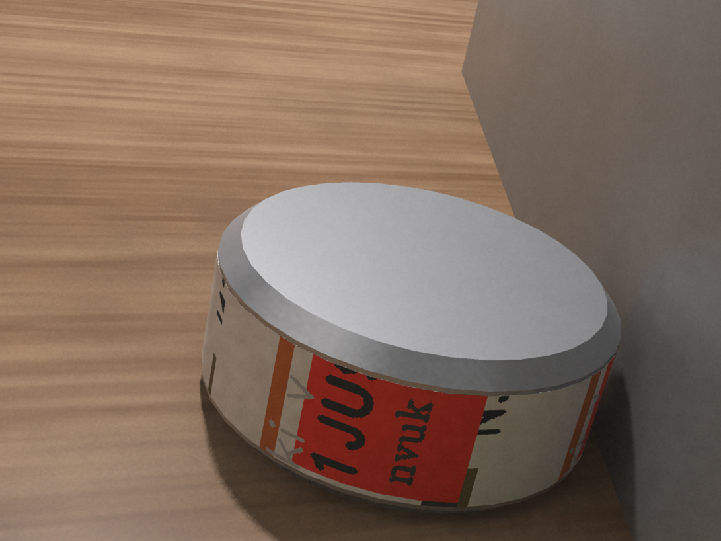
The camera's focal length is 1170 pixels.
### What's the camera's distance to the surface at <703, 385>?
20.9 centimetres

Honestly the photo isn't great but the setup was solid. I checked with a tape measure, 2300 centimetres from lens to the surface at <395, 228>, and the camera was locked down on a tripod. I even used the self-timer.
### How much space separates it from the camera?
About 25.4 centimetres, going by the photo. Is 2300 centimetres a typo?

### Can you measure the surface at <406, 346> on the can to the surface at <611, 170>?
9.4 centimetres

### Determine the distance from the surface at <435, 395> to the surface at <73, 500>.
6.7 centimetres

